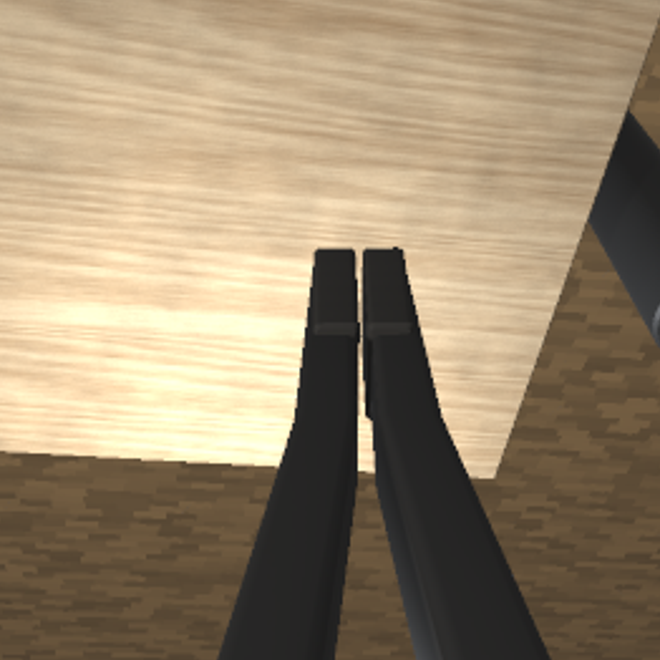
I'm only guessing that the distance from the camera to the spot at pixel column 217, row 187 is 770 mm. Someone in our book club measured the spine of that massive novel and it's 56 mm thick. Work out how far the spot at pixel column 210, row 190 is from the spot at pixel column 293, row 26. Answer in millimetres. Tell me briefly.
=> About 130 mm, straight-line.
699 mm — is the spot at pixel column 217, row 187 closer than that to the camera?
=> yes
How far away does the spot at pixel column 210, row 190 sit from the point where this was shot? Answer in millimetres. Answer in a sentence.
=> I'd say 579 mm.
